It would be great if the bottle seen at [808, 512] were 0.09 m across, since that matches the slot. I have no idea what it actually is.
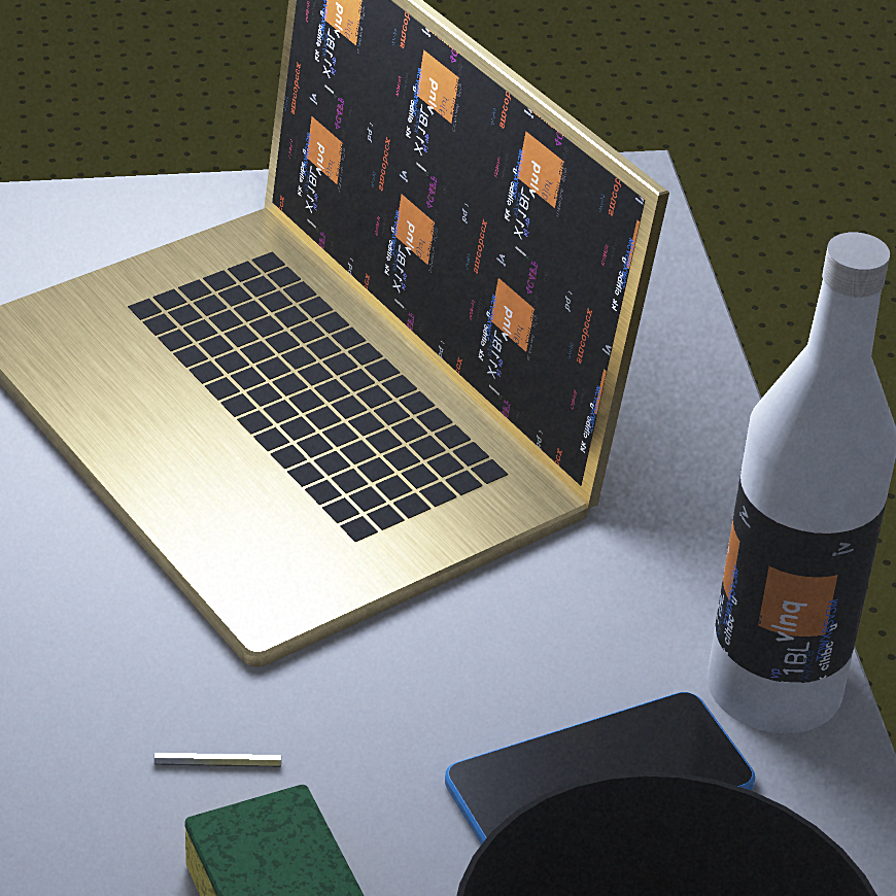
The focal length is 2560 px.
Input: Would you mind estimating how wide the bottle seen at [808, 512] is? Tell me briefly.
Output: The bottle seen at [808, 512] has a width of 0.07 m.
